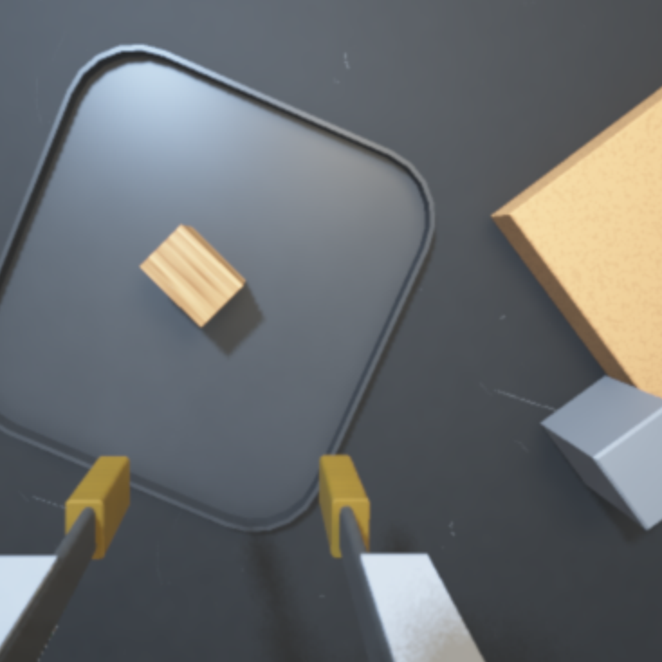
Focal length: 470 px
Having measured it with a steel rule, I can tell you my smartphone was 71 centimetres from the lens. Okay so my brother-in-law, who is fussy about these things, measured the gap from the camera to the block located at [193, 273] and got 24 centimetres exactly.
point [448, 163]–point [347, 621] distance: 30 centimetres
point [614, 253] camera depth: 28.8 centimetres
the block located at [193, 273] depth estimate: 24 centimetres
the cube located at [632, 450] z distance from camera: 28.2 centimetres
